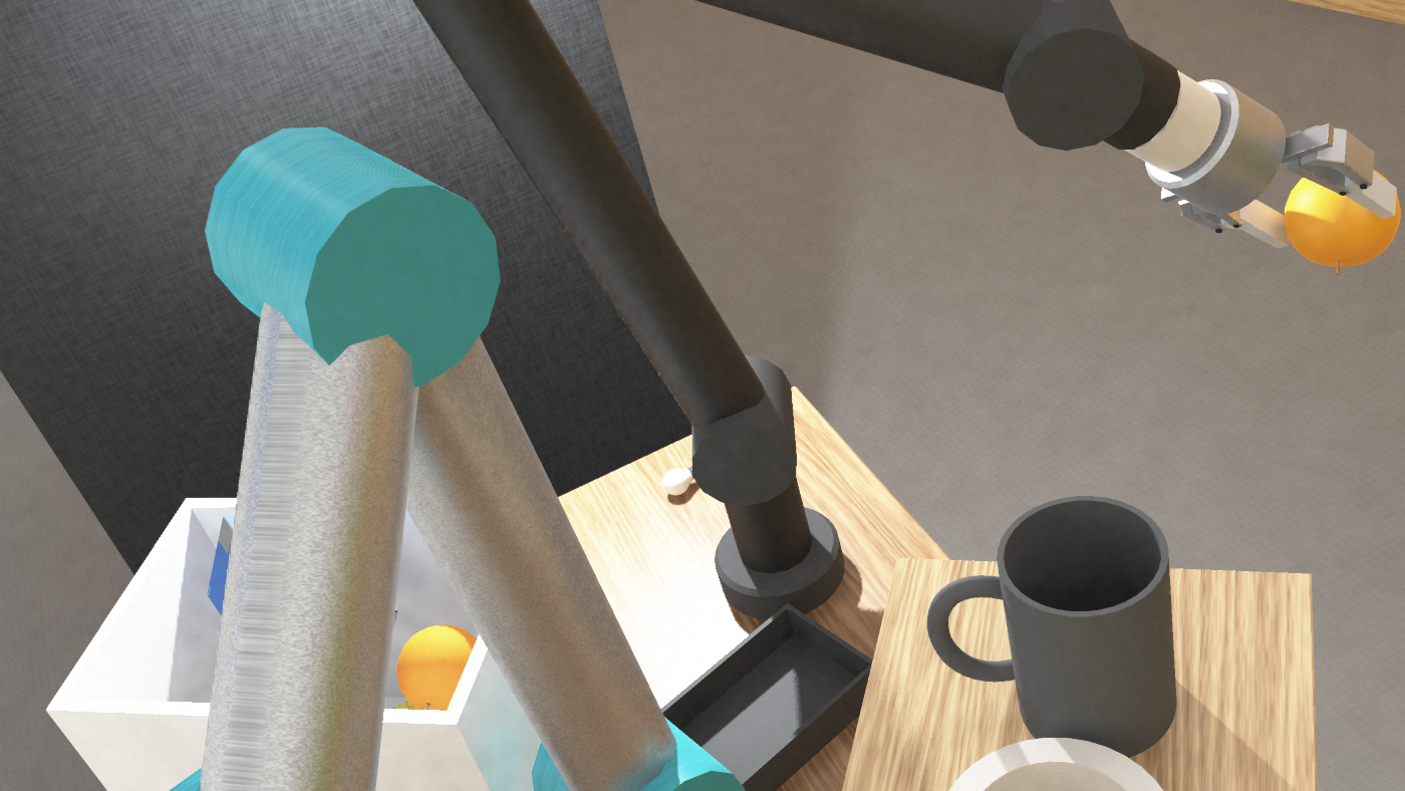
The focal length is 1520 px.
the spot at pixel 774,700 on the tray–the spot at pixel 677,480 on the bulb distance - 26 cm
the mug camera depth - 65.5 cm
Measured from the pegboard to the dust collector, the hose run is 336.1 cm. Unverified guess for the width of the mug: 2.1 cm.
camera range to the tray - 115 cm
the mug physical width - 10.9 cm
